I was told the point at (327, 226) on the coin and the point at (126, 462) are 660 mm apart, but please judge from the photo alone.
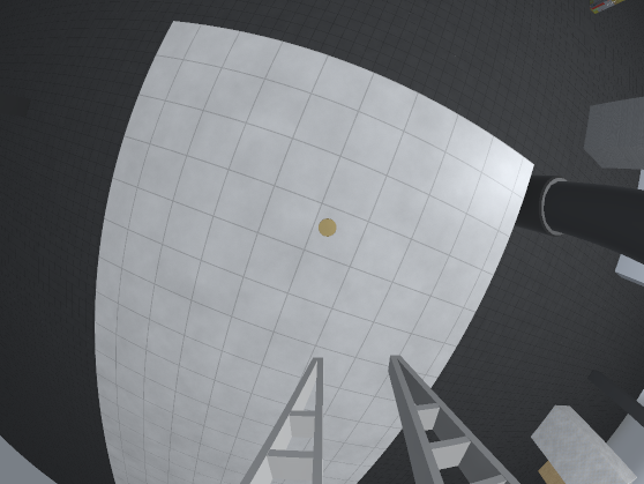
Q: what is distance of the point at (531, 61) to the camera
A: 1007 mm
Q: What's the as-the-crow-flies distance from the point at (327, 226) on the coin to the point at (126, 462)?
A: 711 mm
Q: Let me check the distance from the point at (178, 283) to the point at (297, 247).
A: 166 mm
